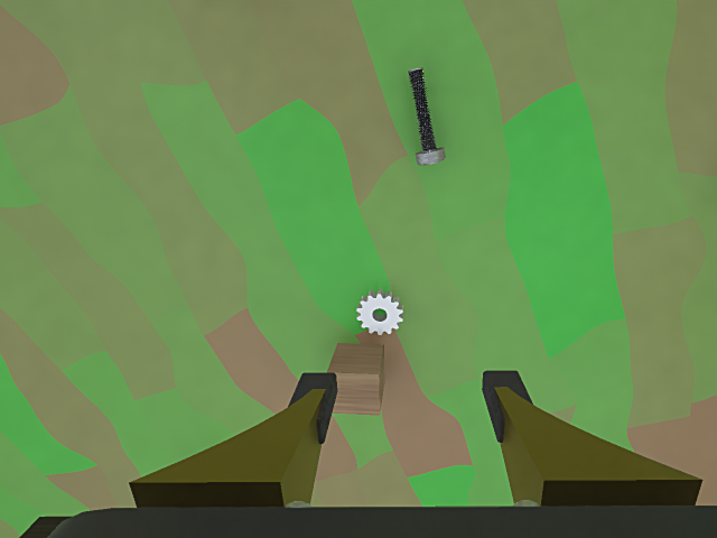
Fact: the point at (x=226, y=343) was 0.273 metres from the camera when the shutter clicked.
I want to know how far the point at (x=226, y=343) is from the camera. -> No need to estimate: it's 0.273 metres.
